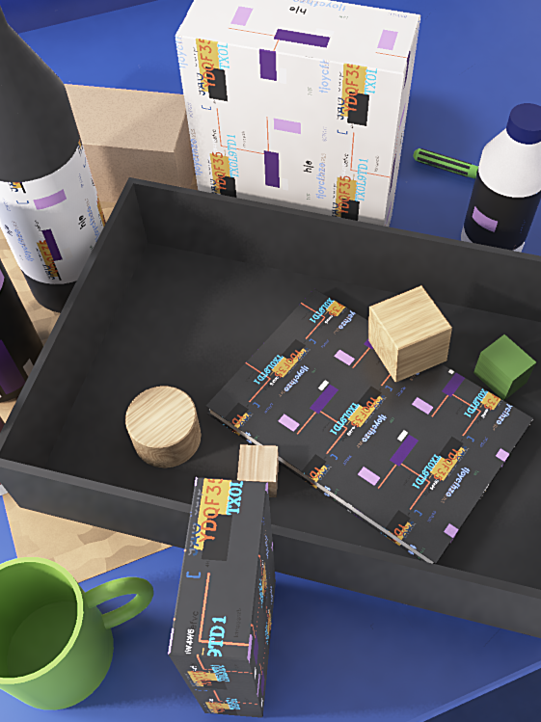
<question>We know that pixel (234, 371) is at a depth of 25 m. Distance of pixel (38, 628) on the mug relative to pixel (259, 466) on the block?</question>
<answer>7.1 inches</answer>
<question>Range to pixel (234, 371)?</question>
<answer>That 25 m doesn't fit this picture. I'd estimate 24.9 inches.</answer>
